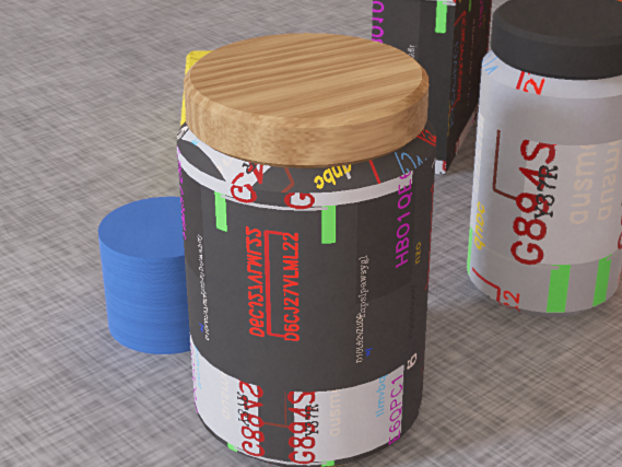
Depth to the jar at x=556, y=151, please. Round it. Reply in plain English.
The camera is 40 cm from the jar at x=556, y=151.
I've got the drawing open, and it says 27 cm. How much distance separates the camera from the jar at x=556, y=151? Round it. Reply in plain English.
27 cm, going by the figure you gave.
